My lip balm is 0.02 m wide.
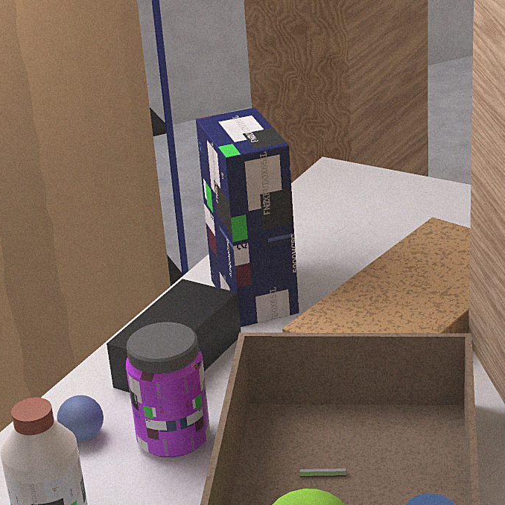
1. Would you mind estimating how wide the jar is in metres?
0.06 m
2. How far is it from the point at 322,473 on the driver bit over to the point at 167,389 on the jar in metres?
0.14 m
